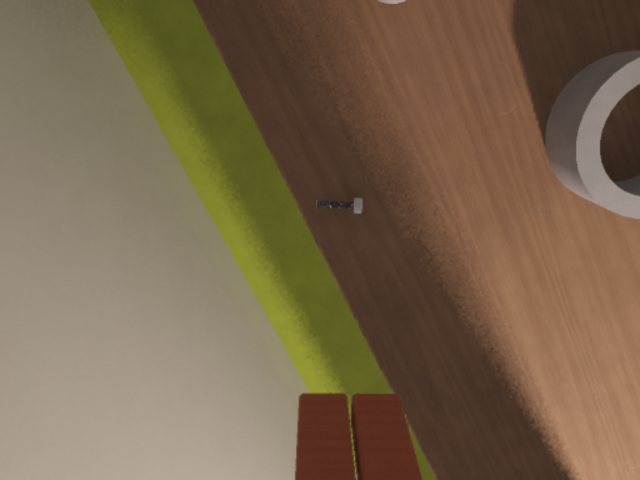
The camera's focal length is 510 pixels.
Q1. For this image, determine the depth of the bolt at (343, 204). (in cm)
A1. 37.4 centimetres

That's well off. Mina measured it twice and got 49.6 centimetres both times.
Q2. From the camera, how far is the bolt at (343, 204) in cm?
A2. 49.6 centimetres

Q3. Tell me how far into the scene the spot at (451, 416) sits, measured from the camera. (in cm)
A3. 58.3 centimetres

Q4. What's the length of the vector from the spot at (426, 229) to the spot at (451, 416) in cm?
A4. 23 centimetres

